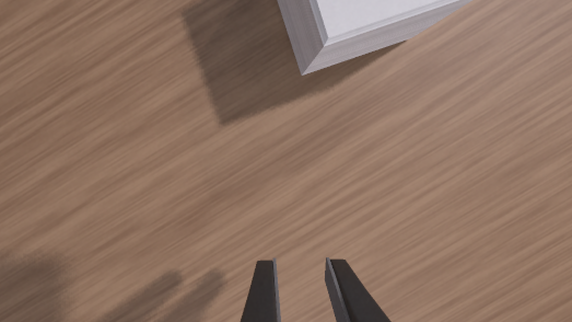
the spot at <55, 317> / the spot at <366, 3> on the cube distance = 16 centimeters
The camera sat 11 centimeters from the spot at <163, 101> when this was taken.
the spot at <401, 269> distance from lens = 12 centimeters
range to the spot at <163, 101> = 11 centimeters
